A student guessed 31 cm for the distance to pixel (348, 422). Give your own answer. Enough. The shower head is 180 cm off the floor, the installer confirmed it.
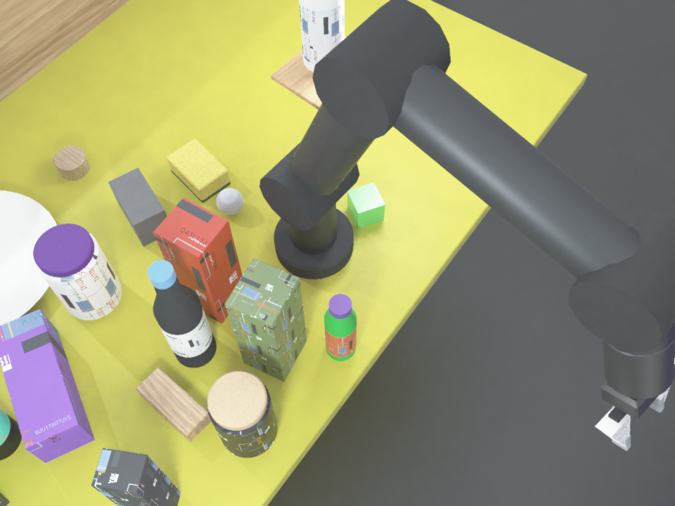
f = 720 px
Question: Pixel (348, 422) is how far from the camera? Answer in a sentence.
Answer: It's about 170 cm away.

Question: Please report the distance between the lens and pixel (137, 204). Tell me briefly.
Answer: About 110 cm.

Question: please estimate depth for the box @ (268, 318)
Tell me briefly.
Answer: 85 cm, roughly.

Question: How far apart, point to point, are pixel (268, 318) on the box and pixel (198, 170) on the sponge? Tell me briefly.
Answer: Around 39 cm, point to point.

